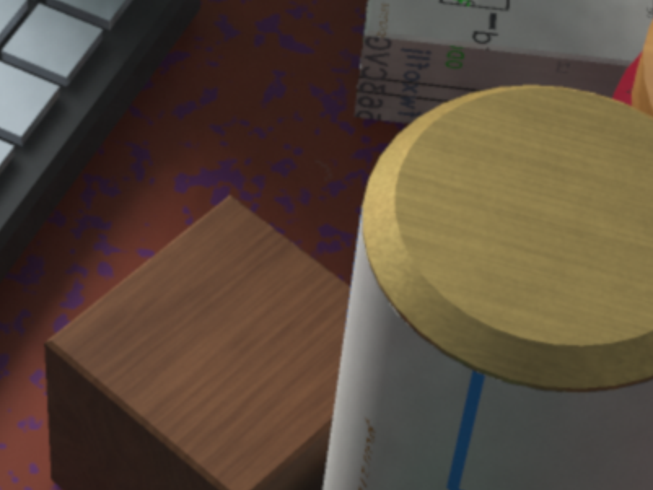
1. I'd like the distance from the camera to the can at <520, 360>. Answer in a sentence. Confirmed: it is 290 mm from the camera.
It's 290 mm away.
